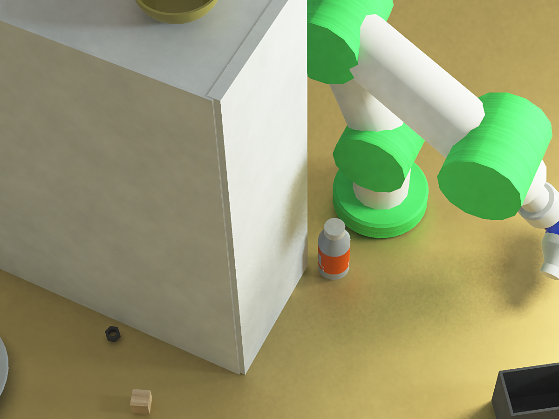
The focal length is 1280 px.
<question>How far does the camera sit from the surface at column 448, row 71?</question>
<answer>~2.1 m</answer>
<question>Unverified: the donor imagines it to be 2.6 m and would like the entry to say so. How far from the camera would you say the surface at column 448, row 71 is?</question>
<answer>~2.1 m</answer>
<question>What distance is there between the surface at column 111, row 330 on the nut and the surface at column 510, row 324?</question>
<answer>~0.6 m</answer>
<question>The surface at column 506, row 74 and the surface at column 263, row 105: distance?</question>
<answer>~0.8 m</answer>
